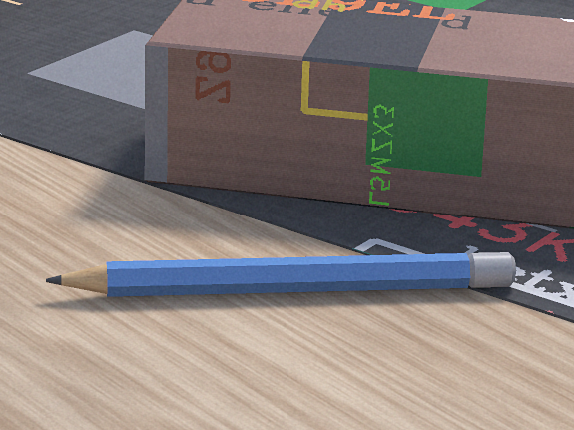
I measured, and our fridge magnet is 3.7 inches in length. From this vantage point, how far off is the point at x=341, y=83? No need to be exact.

The range from the camera to the point at x=341, y=83 is 20 inches.

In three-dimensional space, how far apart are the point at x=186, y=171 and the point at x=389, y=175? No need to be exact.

Straight-line distance, the point at x=186, y=171 to the point at x=389, y=175: 2 inches.

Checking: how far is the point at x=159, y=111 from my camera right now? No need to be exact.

Along the camera's viewing axis, the point at x=159, y=111 is 21 inches out.

